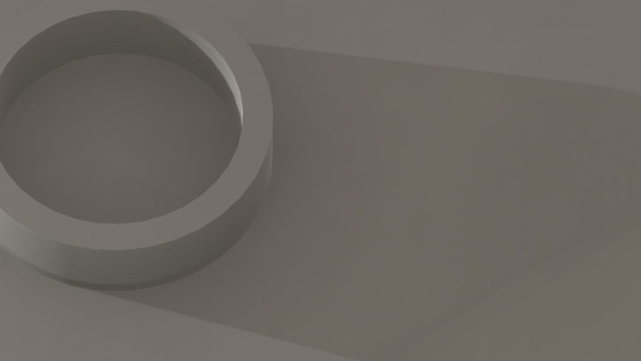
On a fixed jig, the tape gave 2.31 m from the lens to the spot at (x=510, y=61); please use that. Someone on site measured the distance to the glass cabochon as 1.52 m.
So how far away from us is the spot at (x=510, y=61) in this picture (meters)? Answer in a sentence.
The distance between the lens and the spot at (x=510, y=61) is 2.31 m.
